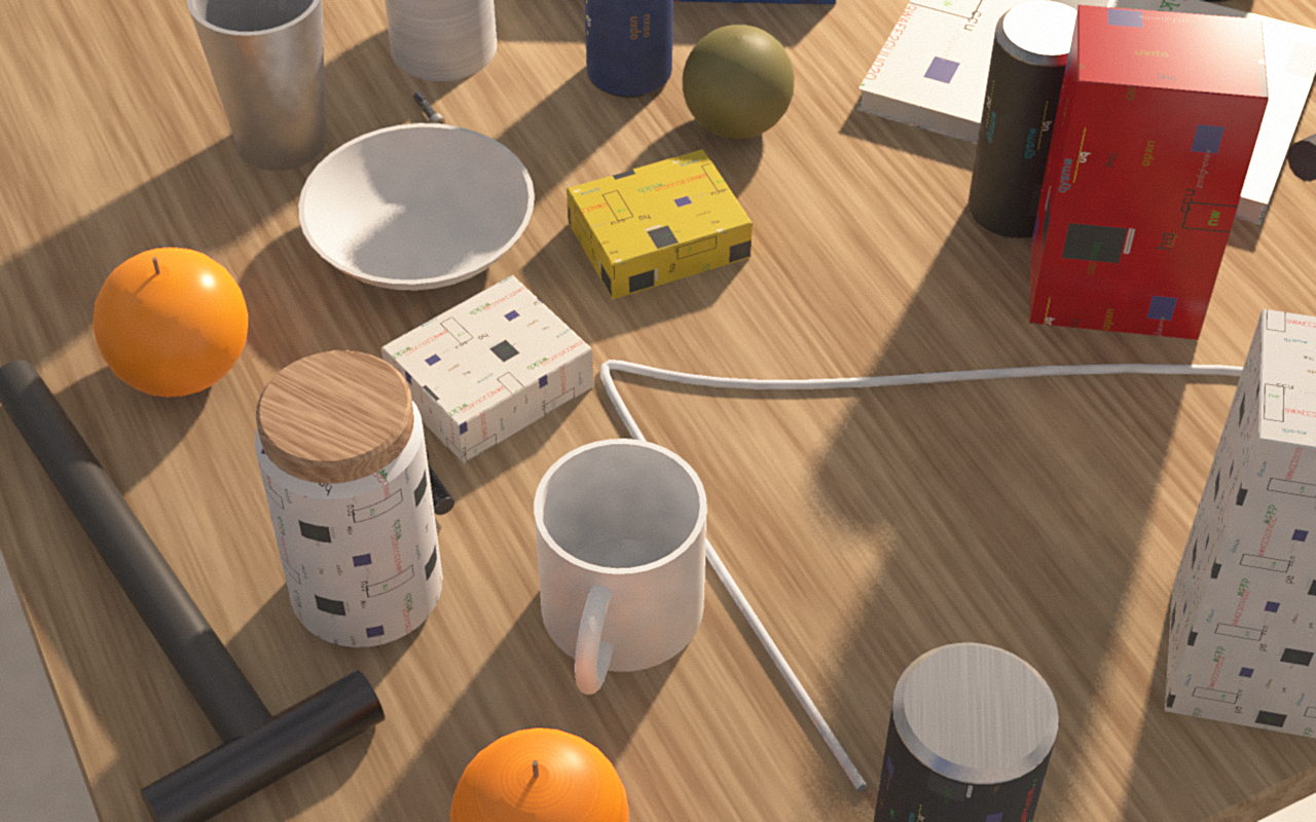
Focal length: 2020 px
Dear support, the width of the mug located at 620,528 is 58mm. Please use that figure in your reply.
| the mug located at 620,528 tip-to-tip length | 84mm. |
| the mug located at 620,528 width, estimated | 58mm. |
